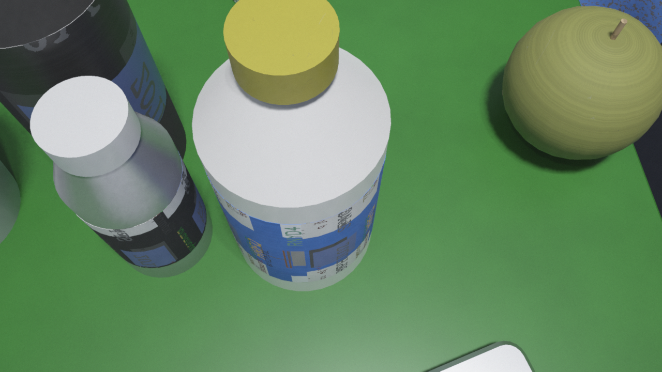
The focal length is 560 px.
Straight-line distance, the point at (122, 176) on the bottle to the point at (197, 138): 3cm.
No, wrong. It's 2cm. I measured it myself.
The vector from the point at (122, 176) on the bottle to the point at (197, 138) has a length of 2cm.
